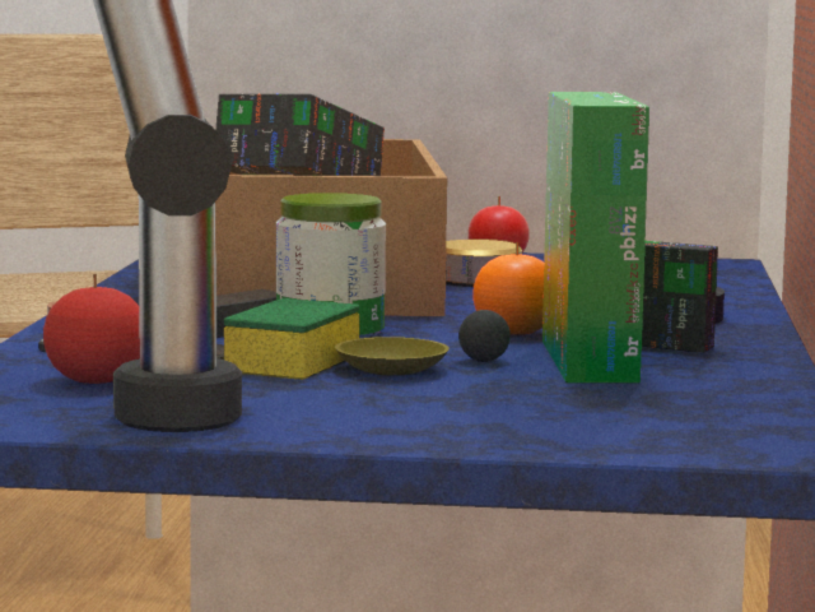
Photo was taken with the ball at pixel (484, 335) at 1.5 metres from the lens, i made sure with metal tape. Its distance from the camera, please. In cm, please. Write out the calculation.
Distance = 150.0 cm, as given
There's nothing to calculate: the depth is 150.0 cm.
